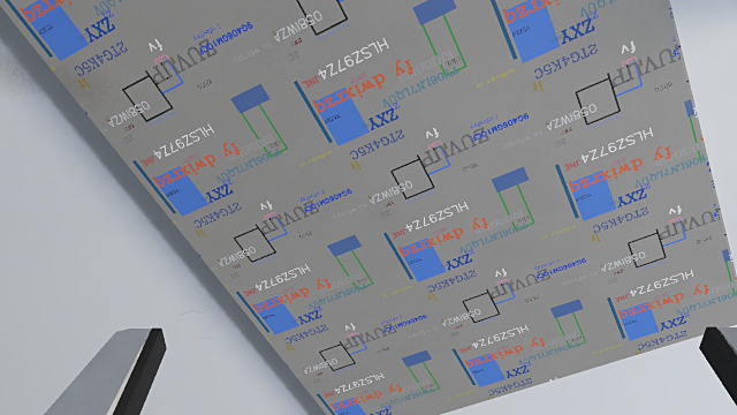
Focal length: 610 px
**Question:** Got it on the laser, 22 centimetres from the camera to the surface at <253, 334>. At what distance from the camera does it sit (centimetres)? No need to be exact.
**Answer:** 22 centimetres.

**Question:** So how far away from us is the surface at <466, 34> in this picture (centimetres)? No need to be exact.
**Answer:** 15 centimetres.

